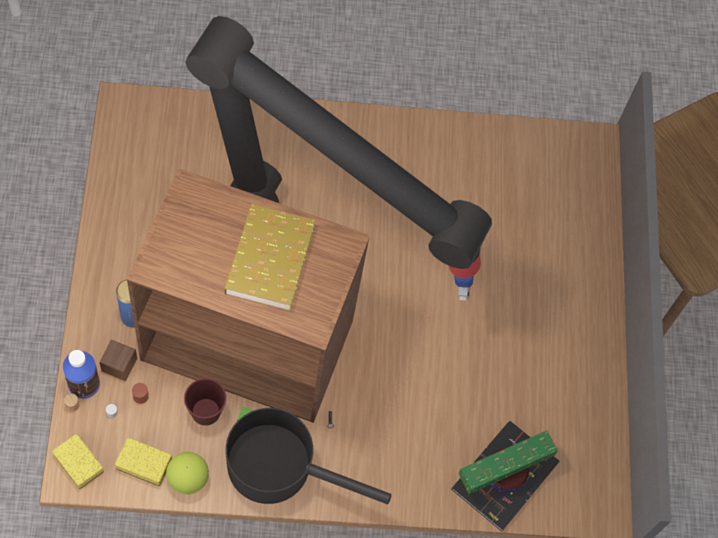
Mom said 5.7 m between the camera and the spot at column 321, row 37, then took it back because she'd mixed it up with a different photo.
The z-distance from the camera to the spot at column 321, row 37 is 4.14 m.
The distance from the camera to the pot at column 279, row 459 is 2.86 m.
